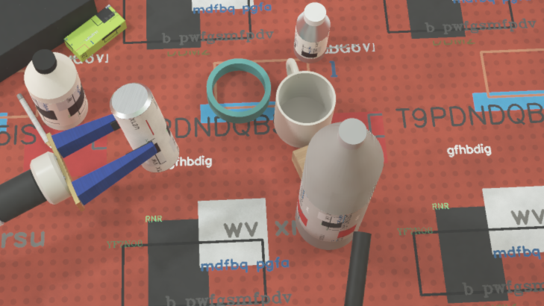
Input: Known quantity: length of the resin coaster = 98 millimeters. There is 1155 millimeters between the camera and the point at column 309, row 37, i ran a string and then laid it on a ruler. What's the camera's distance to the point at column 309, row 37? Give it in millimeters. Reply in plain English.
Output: According to the information above, 1155 millimeters.
